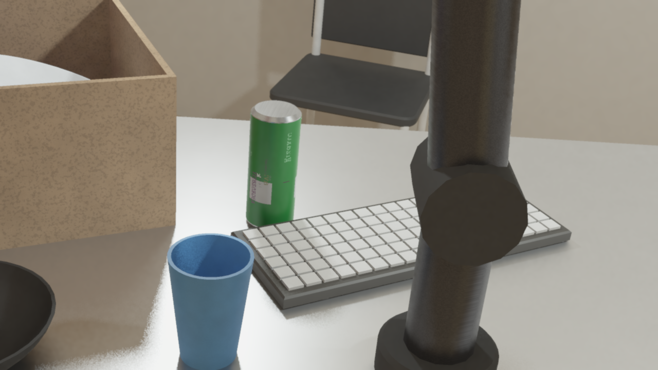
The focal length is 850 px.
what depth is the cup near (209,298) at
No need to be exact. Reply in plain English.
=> Measured from the camera, the cup near (209,298) is 67 centimetres away.
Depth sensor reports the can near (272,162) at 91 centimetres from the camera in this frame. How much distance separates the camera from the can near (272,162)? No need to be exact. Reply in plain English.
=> The can near (272,162) is at a depth of 91 centimetres.
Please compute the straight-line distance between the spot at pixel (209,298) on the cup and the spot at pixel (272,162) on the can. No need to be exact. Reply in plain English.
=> Going straight from the spot at pixel (209,298) on the cup to the spot at pixel (272,162) on the can covers 25 centimetres.
